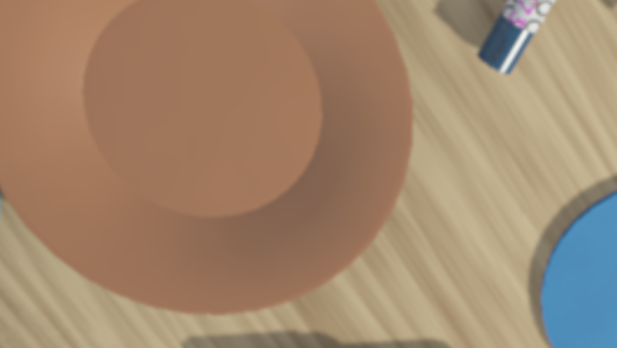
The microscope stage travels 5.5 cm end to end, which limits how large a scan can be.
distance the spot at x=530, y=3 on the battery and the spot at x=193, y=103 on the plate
They're about 13.1 cm apart.

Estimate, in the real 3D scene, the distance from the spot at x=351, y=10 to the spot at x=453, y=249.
My estimate is 10.6 cm.

